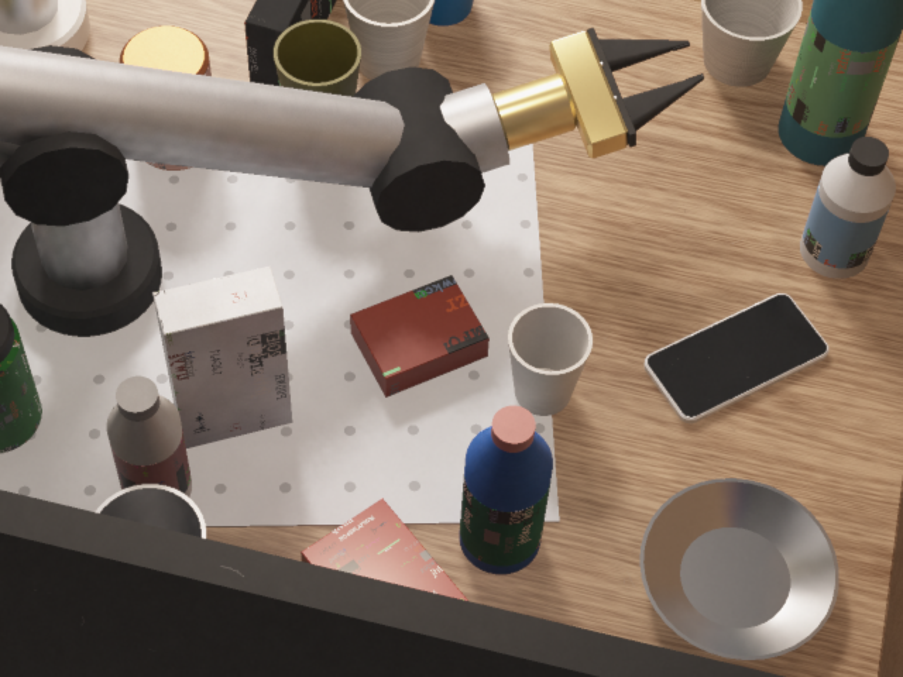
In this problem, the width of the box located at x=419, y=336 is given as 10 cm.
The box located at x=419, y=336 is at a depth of 154 cm.
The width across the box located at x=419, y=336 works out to 10 cm.
